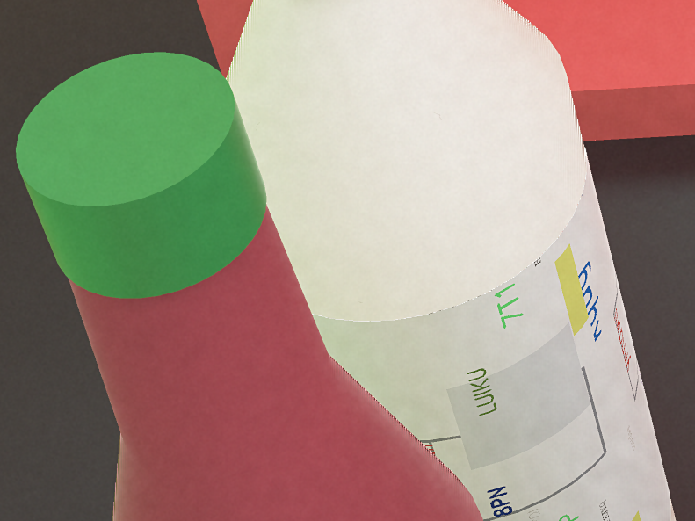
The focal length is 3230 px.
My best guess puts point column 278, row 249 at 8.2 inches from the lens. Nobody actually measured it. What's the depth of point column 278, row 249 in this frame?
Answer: about 17.4 inches
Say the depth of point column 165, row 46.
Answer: about 32.2 inches
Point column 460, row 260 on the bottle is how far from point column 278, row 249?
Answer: about 4.8 inches
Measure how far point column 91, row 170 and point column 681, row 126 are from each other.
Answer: about 13.5 inches
